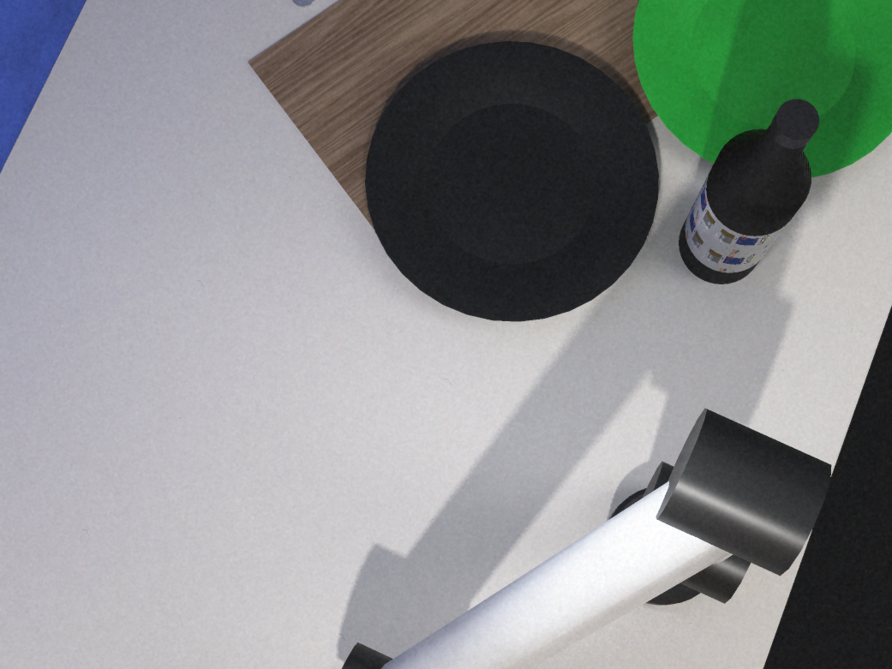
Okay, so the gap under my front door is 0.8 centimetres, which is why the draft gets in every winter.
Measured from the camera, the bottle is 99.8 centimetres away.
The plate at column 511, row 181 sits 120.7 centimetres from the camera.
